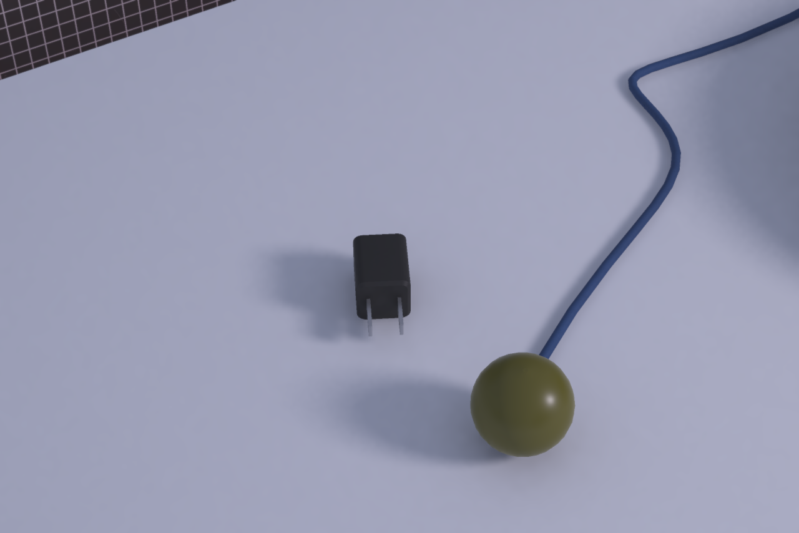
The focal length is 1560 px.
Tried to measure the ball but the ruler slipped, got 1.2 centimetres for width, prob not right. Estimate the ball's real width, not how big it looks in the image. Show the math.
Depth ≈ 58.7 cm
Edge pixels: (470, 404), (574, 404)
Apparent size = 574 - 470 = 104 px
True size = depth × apparent size / focal length = 58.7 × 104 / 1560 = 3.9 cm
